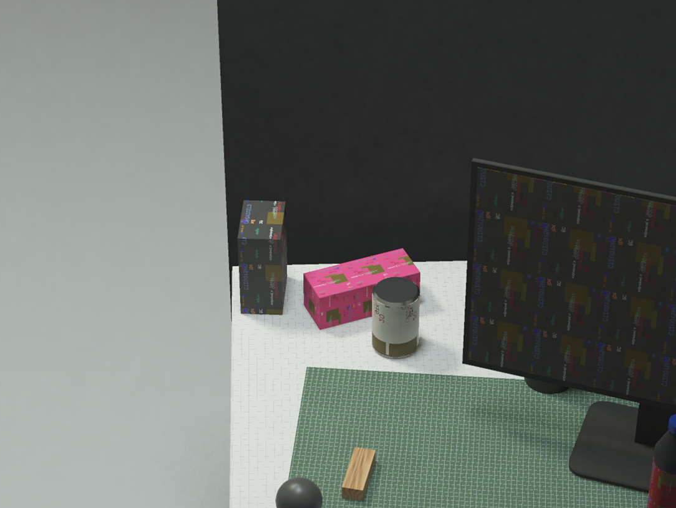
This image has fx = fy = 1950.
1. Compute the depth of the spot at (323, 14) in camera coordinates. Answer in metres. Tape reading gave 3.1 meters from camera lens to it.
3.1 meters
